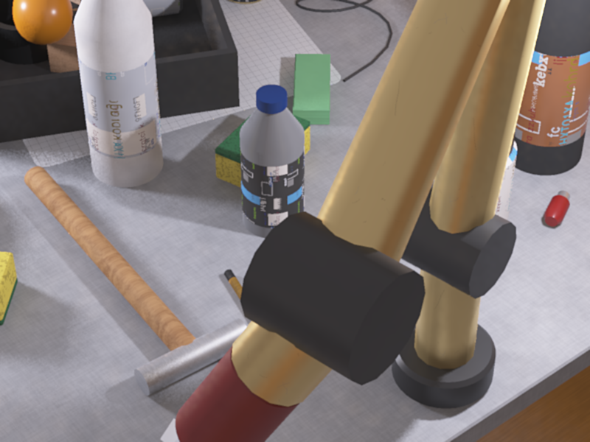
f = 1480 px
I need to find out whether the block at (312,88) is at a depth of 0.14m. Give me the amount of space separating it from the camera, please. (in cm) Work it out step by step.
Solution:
Physical size ≈ 4.0 cm
Edges: (293, 89), (330, 89)
Apparent size = 330 − 293 = 37 px
Depth = focal length × physical size / apparent size = 1480 × 4.0 / 37 = 160.0 cm
